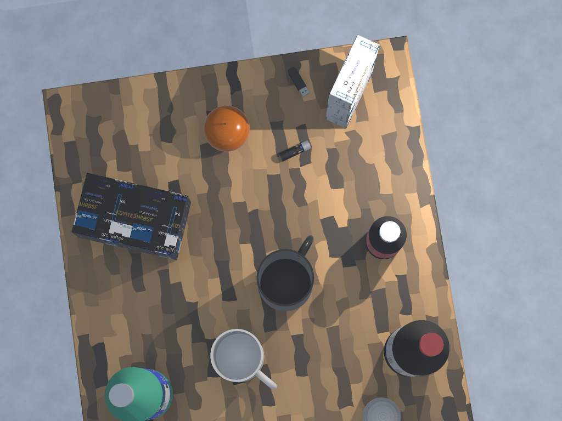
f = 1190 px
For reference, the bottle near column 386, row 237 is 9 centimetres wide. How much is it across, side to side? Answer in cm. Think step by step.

Physical size = 9.0 cm (from the question)
No estimate is needed, so the answer is 9.0 cm.
